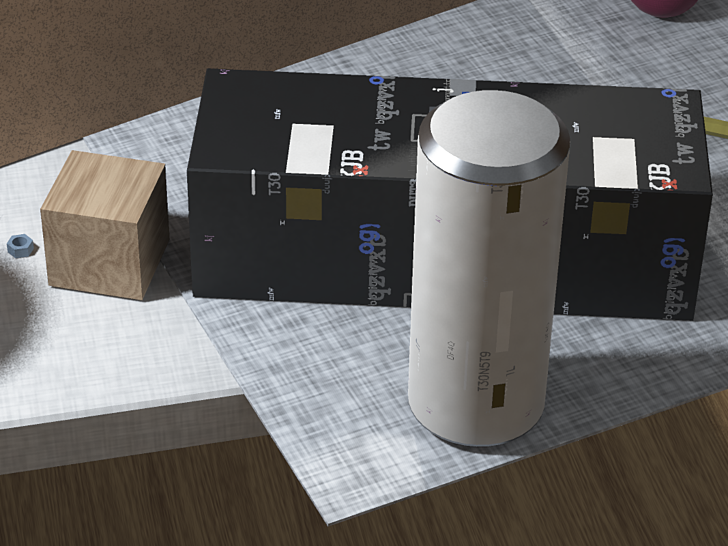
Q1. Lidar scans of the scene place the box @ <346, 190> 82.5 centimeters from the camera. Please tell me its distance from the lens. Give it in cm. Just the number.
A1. 82.5

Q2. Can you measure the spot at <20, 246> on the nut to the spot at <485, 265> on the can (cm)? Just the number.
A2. 24.3

